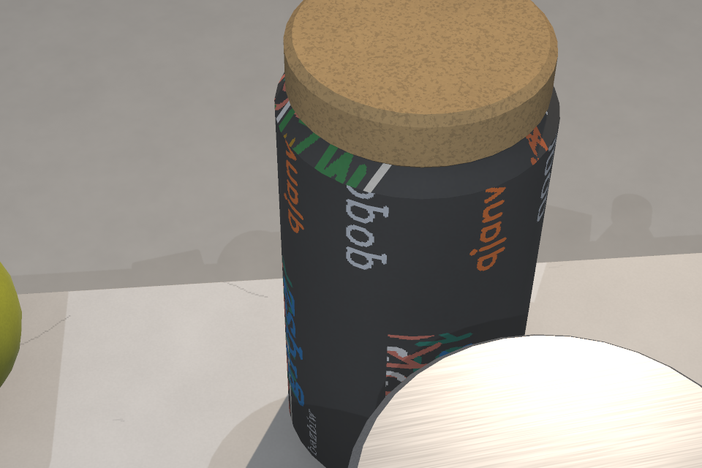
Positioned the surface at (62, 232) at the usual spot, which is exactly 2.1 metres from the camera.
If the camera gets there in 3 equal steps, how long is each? 0.7 metres
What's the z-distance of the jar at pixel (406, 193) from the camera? 0.353 metres
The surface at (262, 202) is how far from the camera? 2.155 metres
